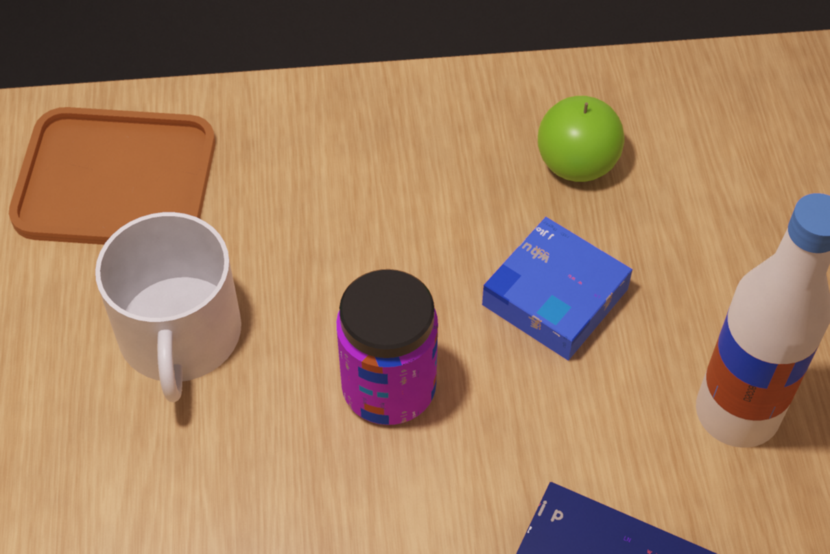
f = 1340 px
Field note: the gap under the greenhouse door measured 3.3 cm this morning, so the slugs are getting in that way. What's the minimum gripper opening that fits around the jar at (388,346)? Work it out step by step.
Distance from the camera ≈ 88.1 cm
Endpoints: (338, 347), (437, 347)
Apparent size = 437 - 338 = 99 px
Physical size = distance from the camera * apparent size / focal length = 88.1 * 99 / 1340 = 6.5 cm
